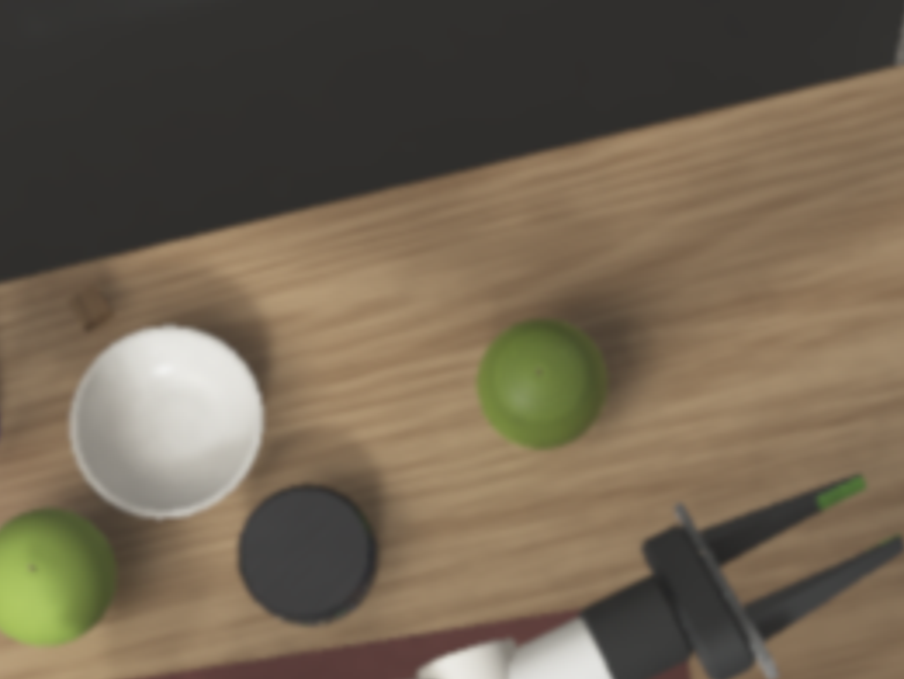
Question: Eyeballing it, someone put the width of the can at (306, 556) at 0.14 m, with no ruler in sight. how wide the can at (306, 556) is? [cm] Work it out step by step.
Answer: Distance from the camera ~ 190.8 cm
Opposite edges: (258, 605), (356, 507)
Span in pixels = sqrt((356 - 258)**2 + (605 - 507)**2) = 139 px
Focal length ~ 3130 px
True span = distance from the camera * span in pixels / focal length = 190.8 * 139 / 3130 = 8.5 cm
